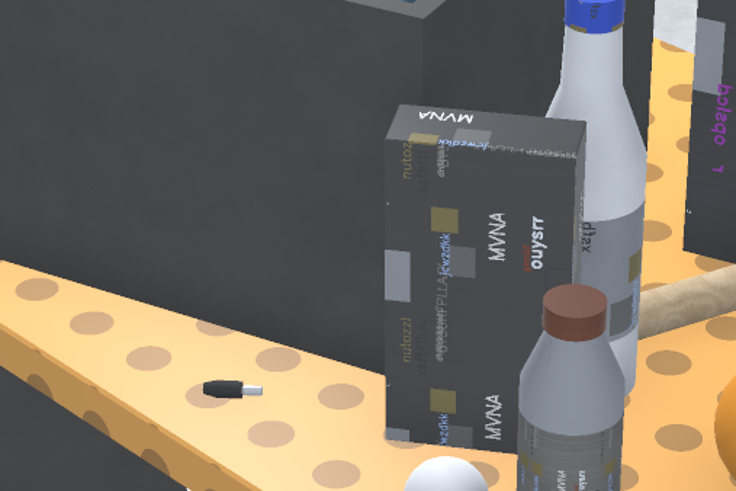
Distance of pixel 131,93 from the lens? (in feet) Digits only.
4.7
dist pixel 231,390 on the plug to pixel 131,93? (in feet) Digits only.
0.6
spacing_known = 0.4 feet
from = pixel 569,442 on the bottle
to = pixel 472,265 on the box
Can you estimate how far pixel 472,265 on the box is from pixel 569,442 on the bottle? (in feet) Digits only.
0.4
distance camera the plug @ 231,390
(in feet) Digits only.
4.6
